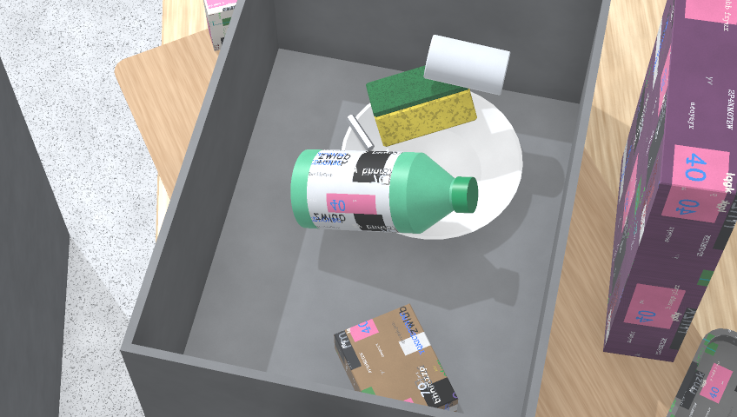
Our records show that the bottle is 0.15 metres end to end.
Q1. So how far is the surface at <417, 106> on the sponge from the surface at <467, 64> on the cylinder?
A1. 0.06 metres

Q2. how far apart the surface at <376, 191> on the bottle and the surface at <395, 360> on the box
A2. Straight line: 0.13 metres.

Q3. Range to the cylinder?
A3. Depth: 1.18 metres.

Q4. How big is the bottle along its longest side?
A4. 0.15 metres.

